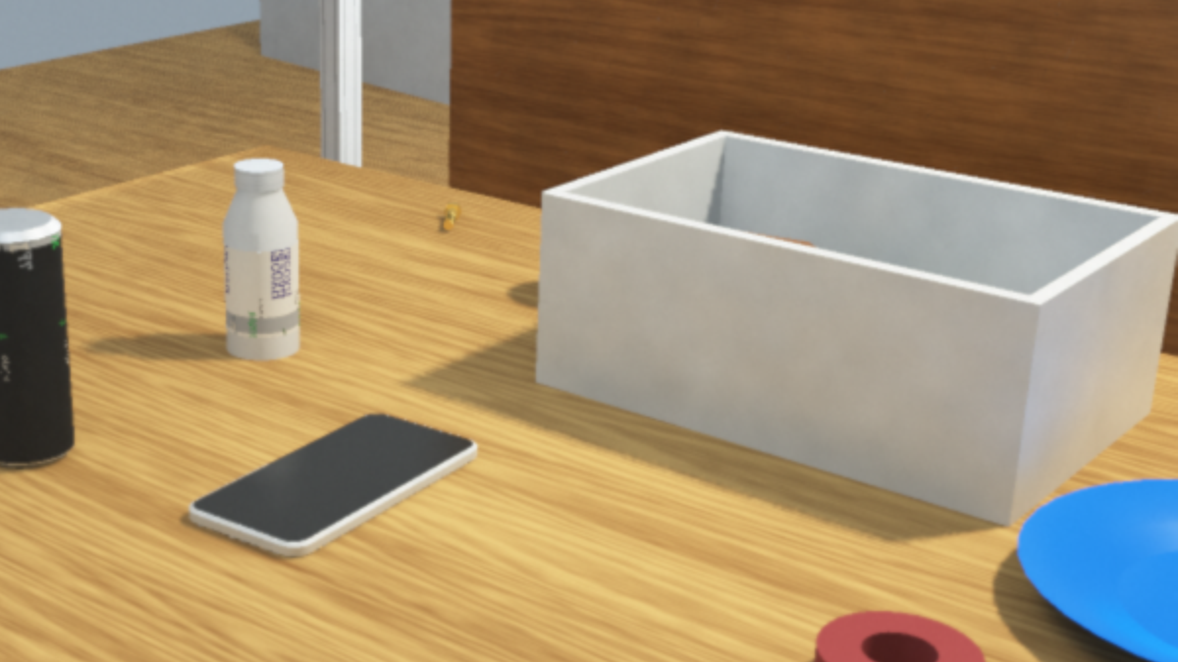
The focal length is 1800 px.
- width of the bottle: 2 inches
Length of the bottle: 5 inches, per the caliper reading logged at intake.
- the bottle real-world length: 5 inches
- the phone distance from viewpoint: 38 inches
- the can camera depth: 38 inches
